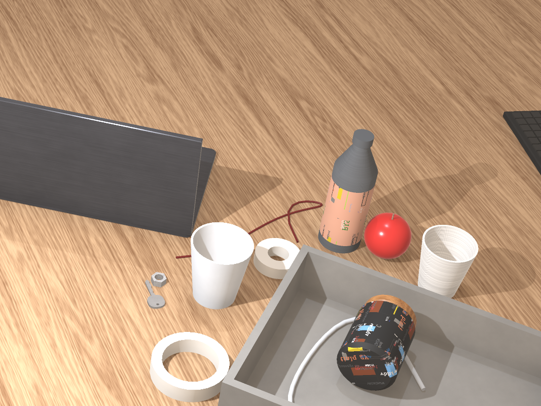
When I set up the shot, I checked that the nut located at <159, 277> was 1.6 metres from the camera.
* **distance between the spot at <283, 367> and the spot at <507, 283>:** 0.37 metres
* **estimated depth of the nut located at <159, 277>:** 1.6 metres
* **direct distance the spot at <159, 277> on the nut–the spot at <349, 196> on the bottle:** 0.27 metres
